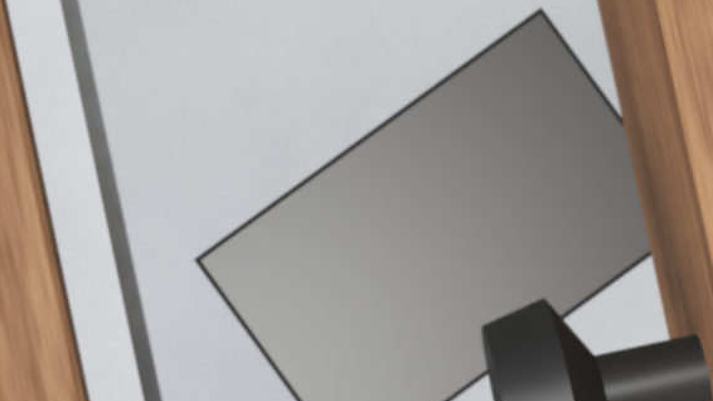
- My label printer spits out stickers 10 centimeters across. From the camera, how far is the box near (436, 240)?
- 51.7 centimeters
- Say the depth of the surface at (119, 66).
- 54.9 centimeters
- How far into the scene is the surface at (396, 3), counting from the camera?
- 55 centimeters
